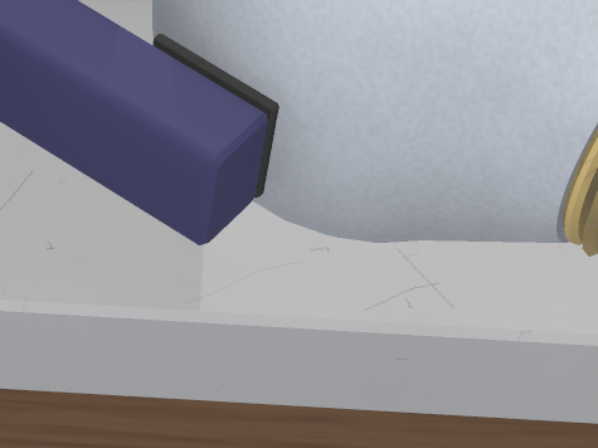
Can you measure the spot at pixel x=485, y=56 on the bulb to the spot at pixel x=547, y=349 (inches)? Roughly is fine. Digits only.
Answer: 22
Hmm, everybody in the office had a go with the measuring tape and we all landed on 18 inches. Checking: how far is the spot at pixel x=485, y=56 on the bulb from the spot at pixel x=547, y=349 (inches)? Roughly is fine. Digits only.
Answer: 18
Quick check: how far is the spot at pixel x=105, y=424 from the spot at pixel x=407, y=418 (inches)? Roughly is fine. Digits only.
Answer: 5
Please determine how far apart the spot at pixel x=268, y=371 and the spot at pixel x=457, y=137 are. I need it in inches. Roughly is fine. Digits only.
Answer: 18
